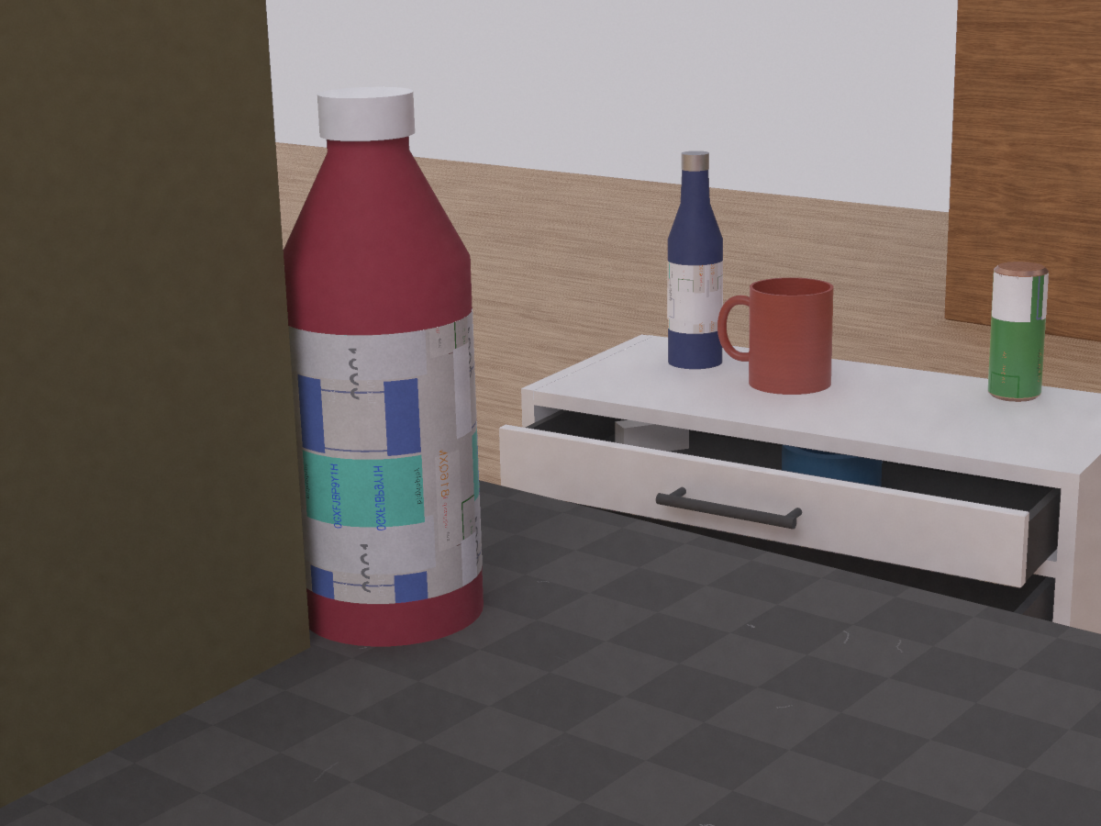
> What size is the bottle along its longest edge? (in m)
0.178 metres
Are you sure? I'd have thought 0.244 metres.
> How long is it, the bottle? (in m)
0.178 metres
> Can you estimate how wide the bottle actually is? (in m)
0.058 metres
